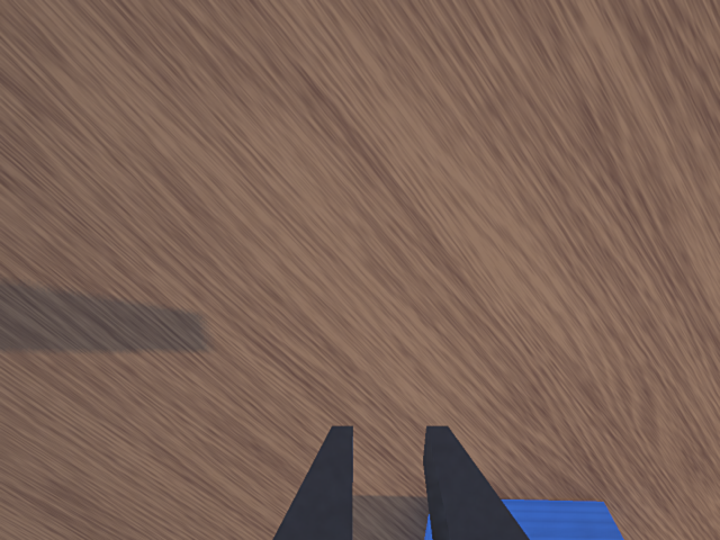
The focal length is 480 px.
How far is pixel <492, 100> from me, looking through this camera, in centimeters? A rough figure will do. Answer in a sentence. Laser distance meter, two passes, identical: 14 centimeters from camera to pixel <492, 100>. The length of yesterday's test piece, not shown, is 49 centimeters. Pixel <492, 100> sits 14 centimeters from the camera.
